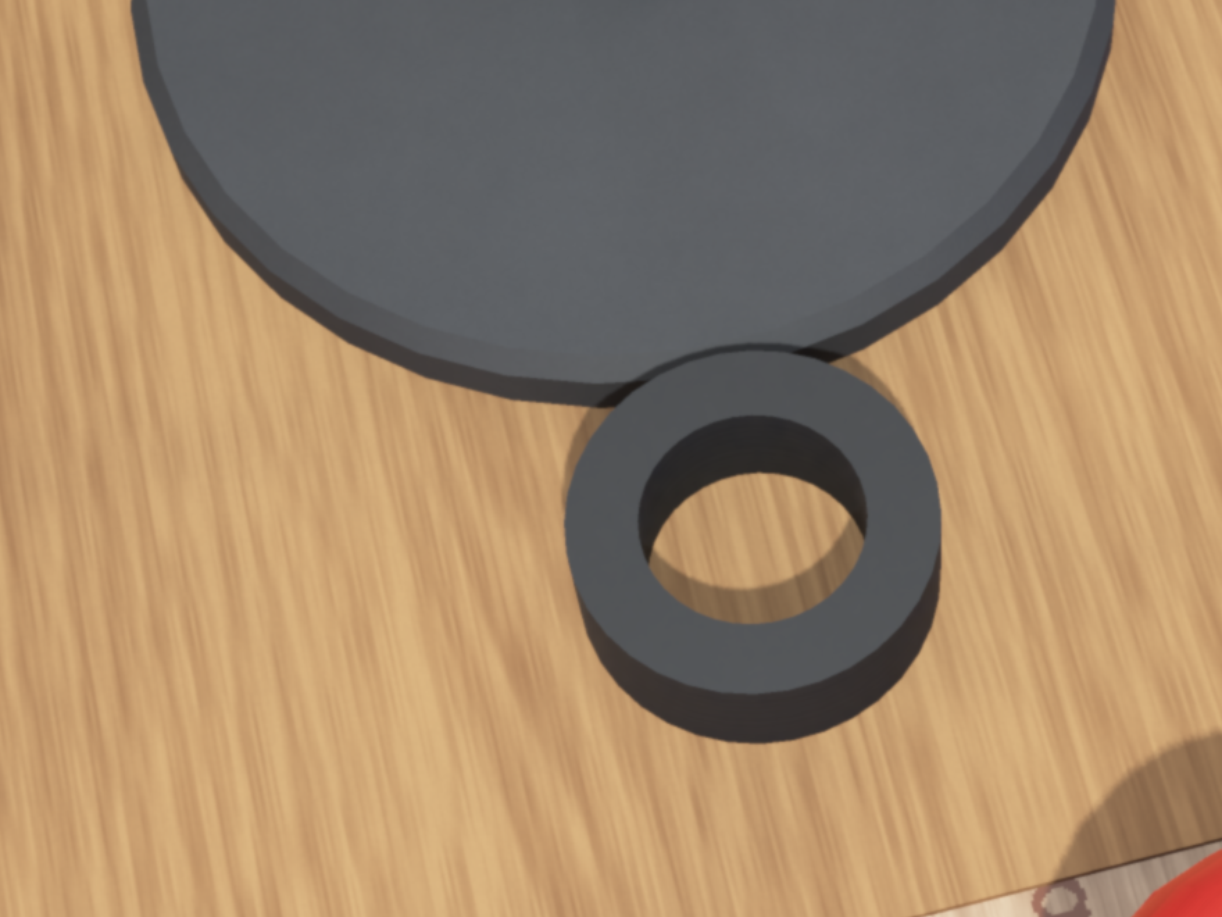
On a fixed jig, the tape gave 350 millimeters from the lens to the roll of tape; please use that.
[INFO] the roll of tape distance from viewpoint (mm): 350
